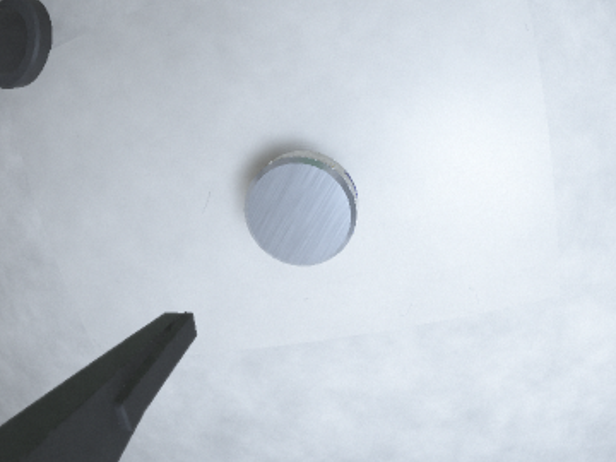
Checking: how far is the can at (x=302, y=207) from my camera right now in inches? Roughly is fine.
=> 13 inches
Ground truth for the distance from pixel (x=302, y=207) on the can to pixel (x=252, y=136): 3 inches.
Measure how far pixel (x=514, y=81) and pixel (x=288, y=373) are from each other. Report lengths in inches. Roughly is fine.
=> 13 inches
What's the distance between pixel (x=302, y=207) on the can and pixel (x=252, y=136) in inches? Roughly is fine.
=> 3 inches
